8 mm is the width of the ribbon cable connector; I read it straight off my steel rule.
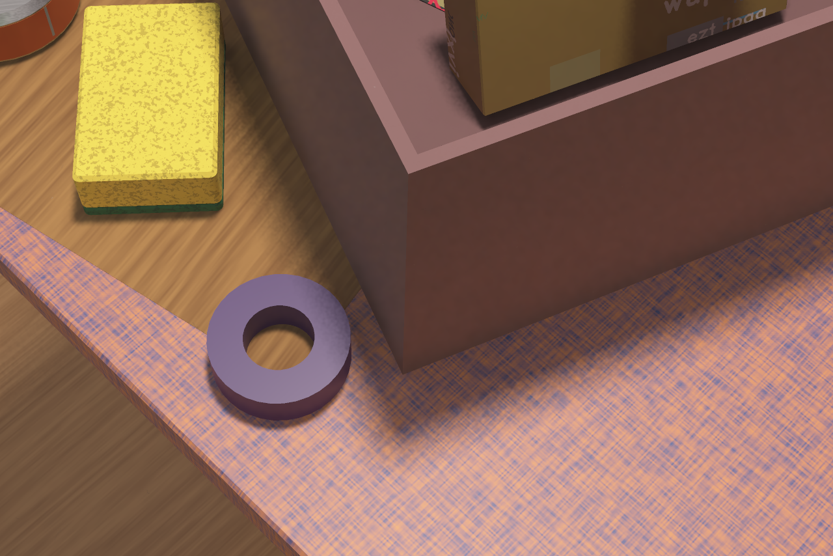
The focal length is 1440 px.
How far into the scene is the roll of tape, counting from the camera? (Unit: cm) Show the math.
True span: about 6.4 cm
Endpoints: (207, 347), (351, 347)
Span in the image = 351 - 207 = 144 px
Distance from the camera = focal length * true span / span in the image = 1440 * 6.4 / 144 = 64.0 cm
